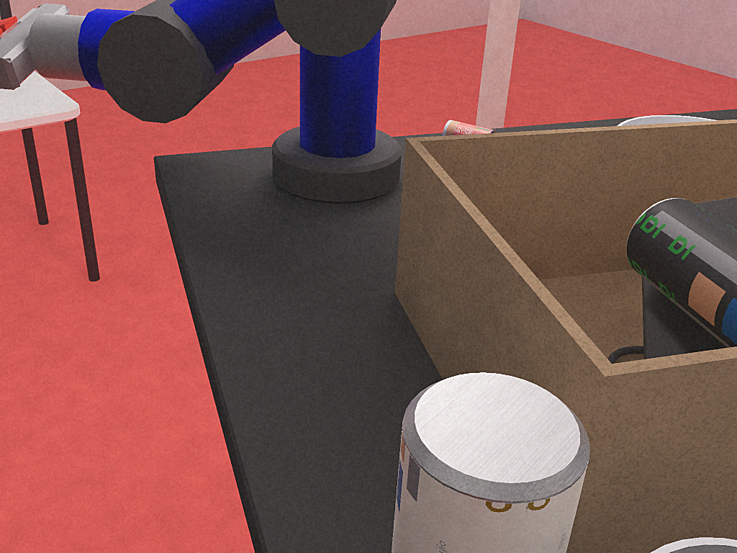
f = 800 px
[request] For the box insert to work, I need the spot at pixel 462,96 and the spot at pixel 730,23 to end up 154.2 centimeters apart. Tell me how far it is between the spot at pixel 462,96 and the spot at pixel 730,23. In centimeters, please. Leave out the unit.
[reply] 146.7
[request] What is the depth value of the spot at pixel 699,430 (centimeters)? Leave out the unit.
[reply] 34.4
